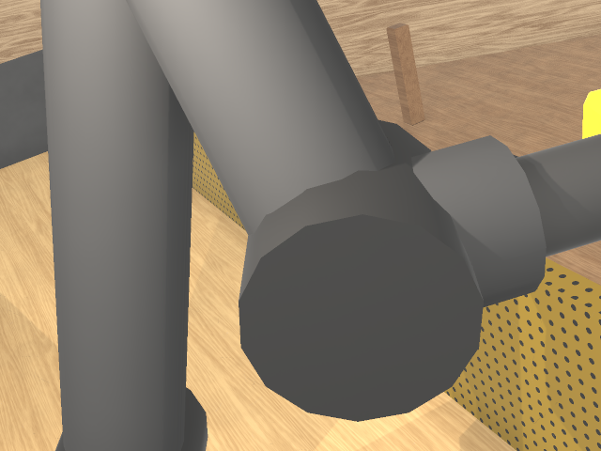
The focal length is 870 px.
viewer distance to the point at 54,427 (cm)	80.3
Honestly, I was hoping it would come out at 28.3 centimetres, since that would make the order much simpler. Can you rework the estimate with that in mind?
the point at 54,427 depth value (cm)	80.3
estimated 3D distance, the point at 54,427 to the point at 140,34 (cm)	52.7
